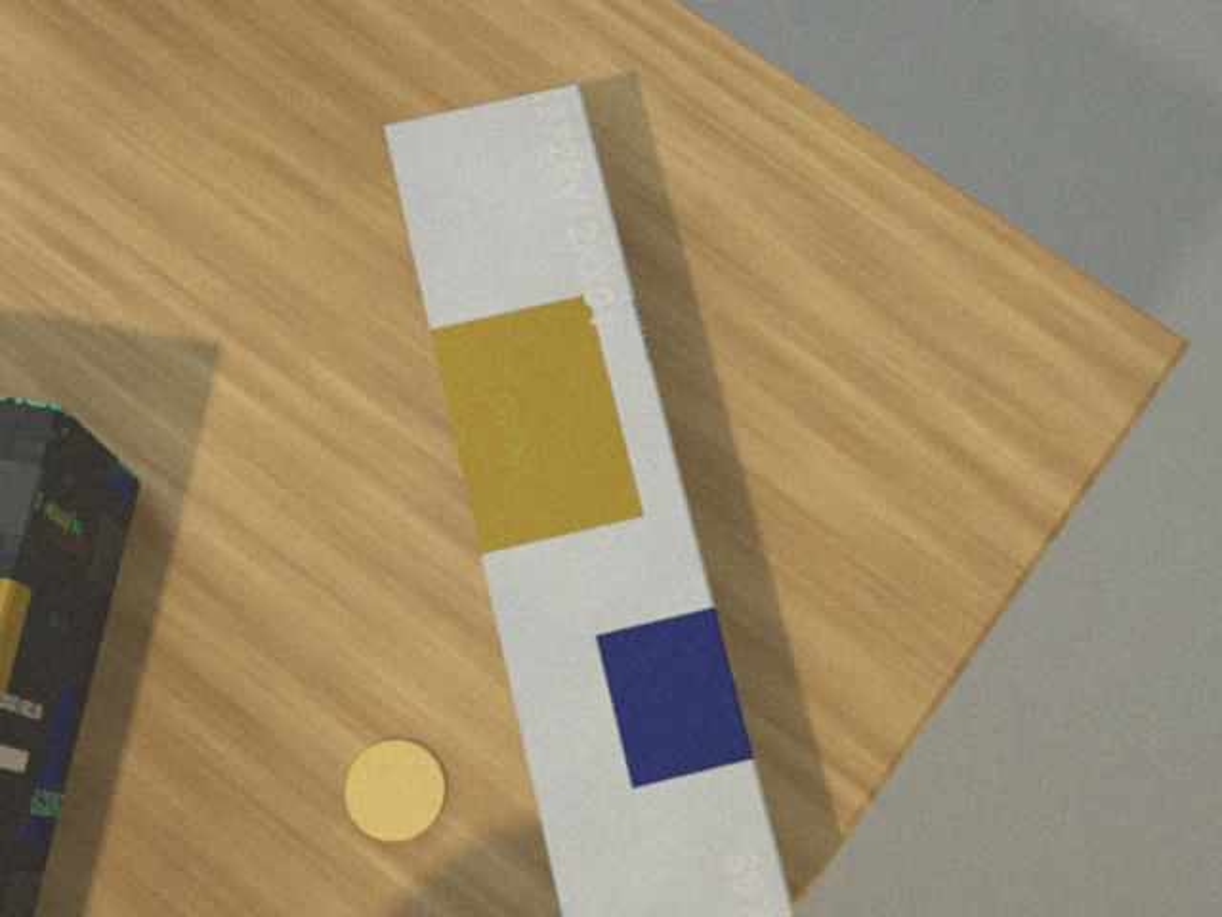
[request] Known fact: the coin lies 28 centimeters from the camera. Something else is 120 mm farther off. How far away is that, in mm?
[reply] 400 mm
